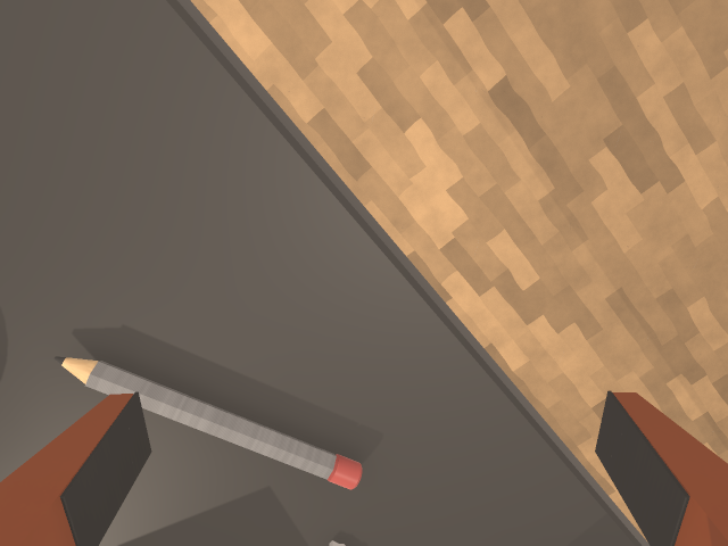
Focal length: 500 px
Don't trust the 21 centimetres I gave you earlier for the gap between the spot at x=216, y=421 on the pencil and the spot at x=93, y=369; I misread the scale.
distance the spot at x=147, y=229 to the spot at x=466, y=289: 79 centimetres
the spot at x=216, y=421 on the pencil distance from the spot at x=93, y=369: 4 centimetres
